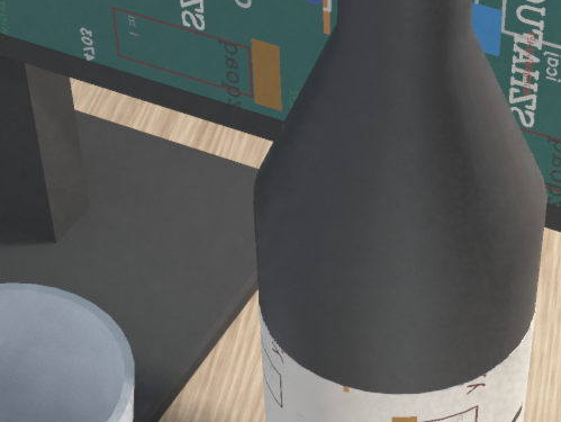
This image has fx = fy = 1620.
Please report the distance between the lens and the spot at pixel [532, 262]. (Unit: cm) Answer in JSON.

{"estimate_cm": 41.1}

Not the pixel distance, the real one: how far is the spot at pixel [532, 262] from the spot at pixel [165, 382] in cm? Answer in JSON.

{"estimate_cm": 23.2}

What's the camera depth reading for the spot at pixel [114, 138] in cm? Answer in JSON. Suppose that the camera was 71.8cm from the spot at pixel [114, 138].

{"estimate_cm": 71.8}

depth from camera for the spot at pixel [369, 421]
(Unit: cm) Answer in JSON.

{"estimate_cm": 42.4}

